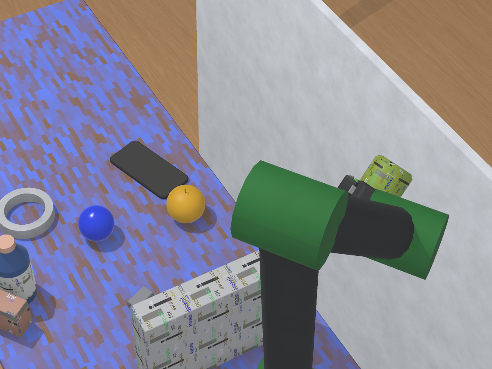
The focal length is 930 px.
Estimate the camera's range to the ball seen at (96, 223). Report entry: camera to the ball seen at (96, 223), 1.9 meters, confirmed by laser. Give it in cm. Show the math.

Depth = 190.0 cm (given)
So the depth is 190.0 cm.
